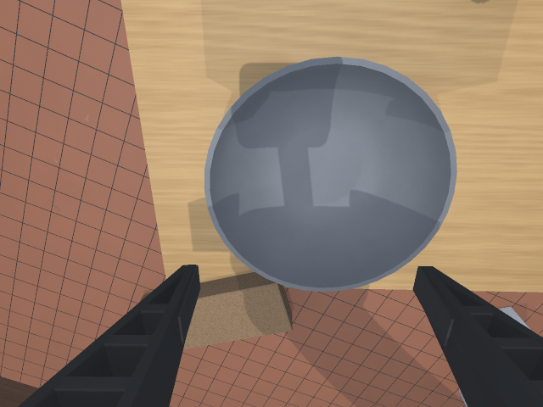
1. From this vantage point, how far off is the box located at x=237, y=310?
Close to 9.9 inches.
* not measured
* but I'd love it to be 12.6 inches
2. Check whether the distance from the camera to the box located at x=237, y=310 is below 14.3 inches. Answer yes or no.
yes
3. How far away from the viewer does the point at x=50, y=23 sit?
It's roughly 7.8 inches from the lens.
